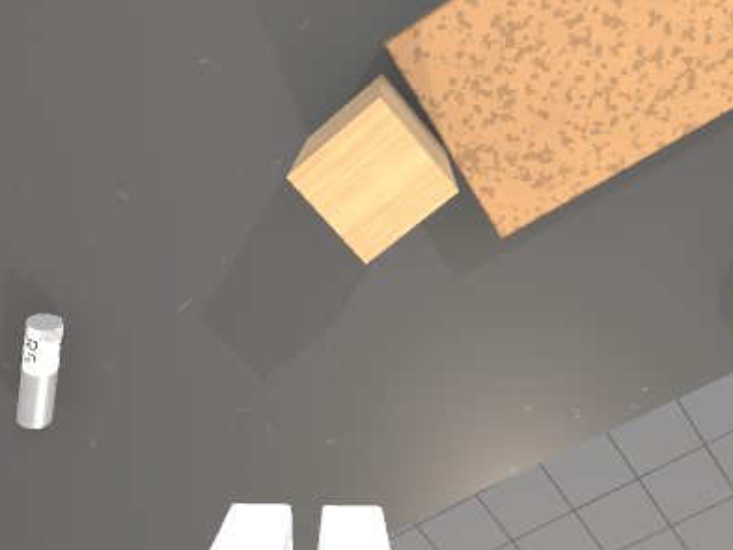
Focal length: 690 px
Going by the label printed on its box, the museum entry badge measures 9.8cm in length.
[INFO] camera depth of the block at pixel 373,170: 20.9cm.
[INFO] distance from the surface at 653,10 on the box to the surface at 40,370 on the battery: 27.3cm.
